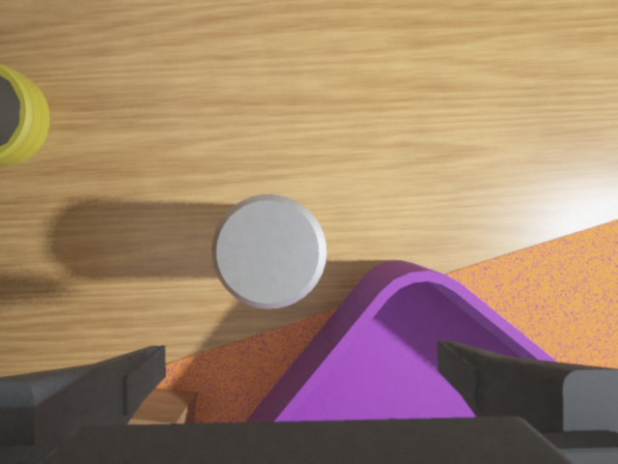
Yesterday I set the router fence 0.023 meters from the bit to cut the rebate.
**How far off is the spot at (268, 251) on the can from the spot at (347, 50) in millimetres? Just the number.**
221

